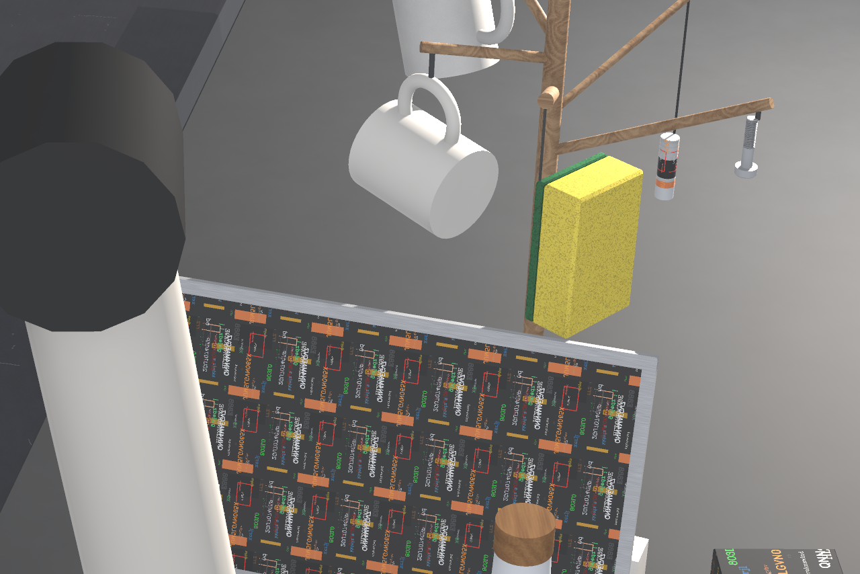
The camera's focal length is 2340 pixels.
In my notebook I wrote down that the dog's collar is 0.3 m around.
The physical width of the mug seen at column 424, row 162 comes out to 0.1 m.
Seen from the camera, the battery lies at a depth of 1.7 m.
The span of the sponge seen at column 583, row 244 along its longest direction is 0.1 m.
